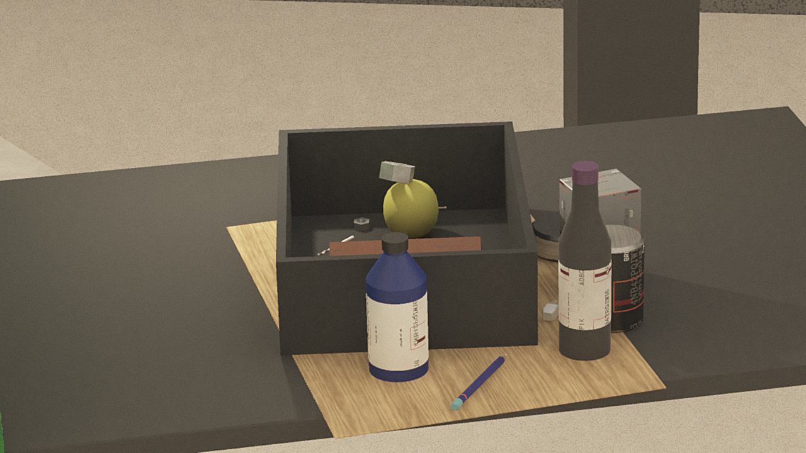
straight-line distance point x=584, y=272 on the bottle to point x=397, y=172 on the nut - 1.3 ft
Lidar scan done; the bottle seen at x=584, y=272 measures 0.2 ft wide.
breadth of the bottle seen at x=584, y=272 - 0.2 ft
